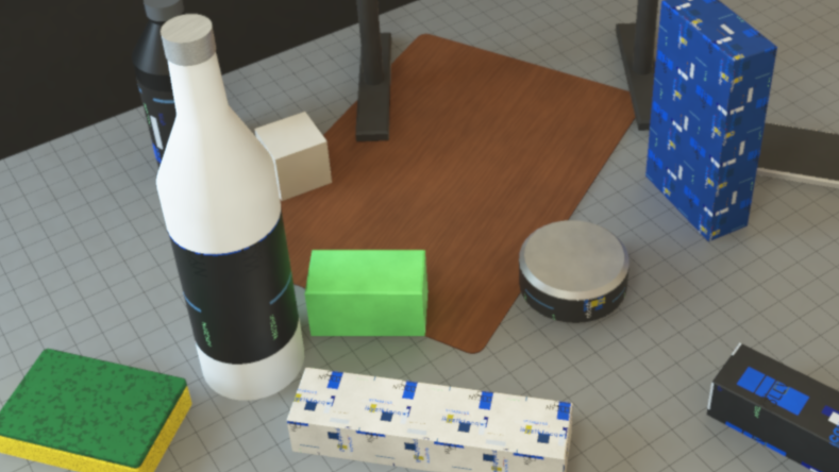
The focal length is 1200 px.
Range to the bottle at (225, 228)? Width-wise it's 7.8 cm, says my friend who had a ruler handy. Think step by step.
Real size = 7.8 cm (given)
Opposite edges: (166, 220), (278, 193)
Size in pixels = √((278 − 166)² + (220 − 193)²) = 115 px
Depth = focal length × real size / size in pixels = 1200 × 7.8 / 115 = 81.4 cm
